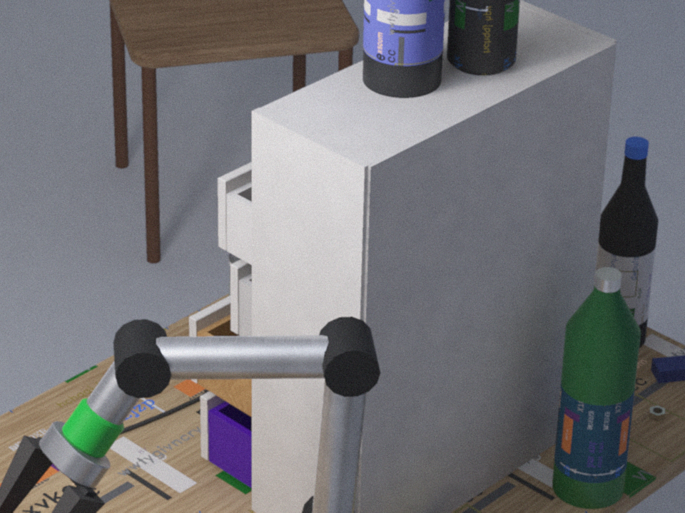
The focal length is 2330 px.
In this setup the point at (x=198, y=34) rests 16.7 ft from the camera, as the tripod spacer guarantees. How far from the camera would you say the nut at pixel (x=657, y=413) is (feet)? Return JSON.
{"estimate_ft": 11.3}
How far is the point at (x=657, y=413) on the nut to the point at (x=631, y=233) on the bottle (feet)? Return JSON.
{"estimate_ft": 0.9}
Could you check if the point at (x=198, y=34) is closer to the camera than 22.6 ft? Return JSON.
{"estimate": true}
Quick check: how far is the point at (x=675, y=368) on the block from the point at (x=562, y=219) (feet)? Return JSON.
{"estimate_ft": 1.5}
